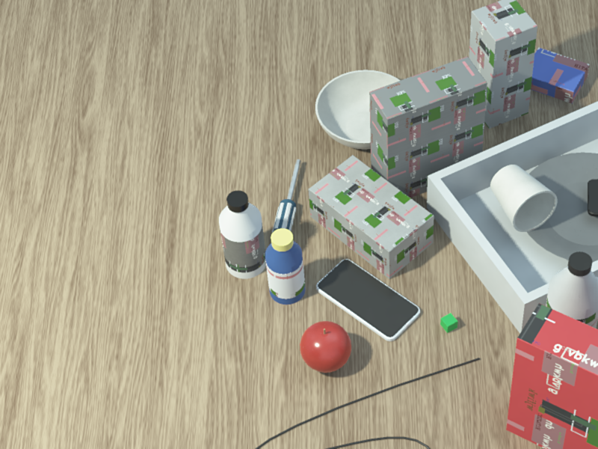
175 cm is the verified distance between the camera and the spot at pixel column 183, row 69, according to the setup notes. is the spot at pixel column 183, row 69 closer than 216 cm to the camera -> yes
